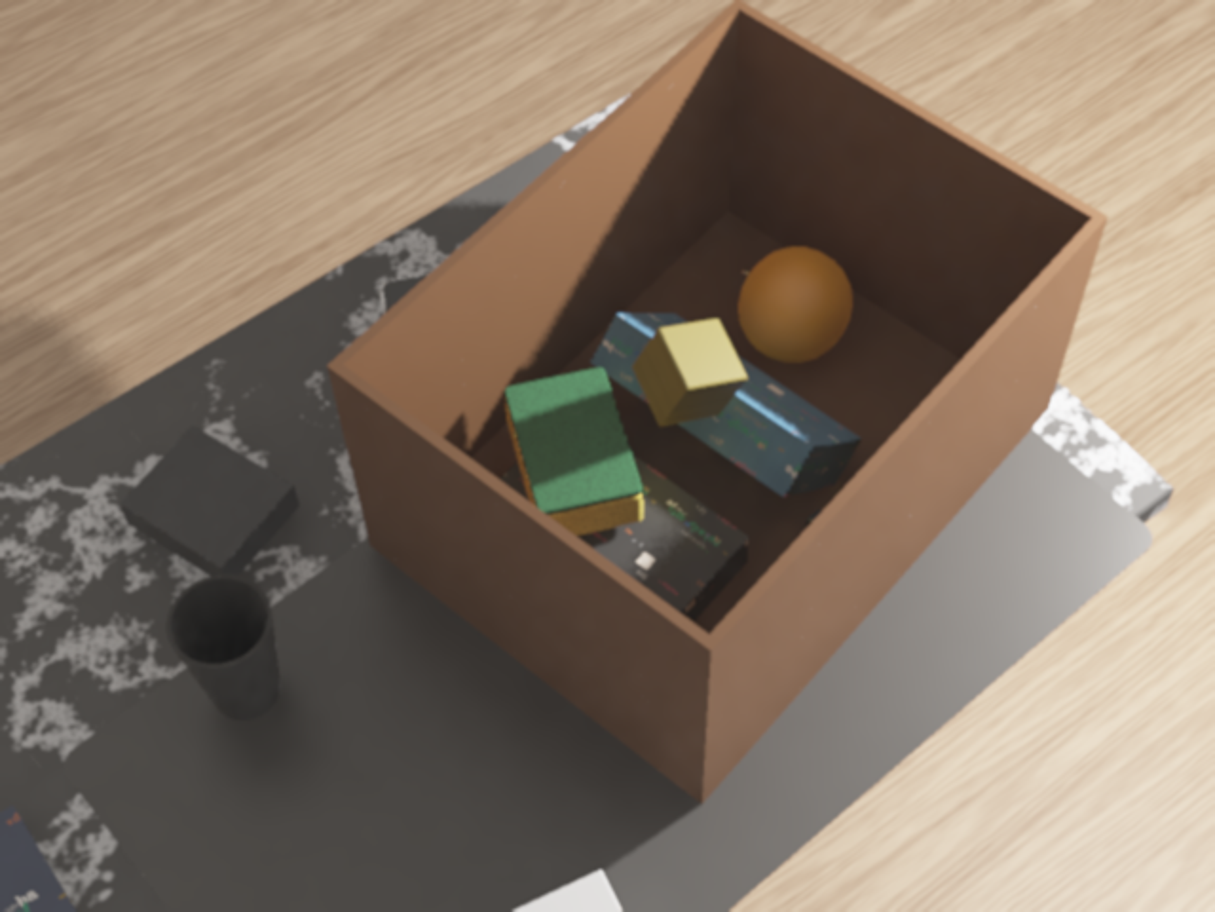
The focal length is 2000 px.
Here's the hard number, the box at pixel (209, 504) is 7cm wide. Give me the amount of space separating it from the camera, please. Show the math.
Actual size = 7.0 cm (your figure)
Edge pixels: (153, 468), (267, 540)
Size in pixels = sqrt((267 - 153)^2 + (540 - 468)^2) = 135 px
Depth = focal length * actual size / size in pixels = 2000 * 7.0 / 135 = 103.7 cm
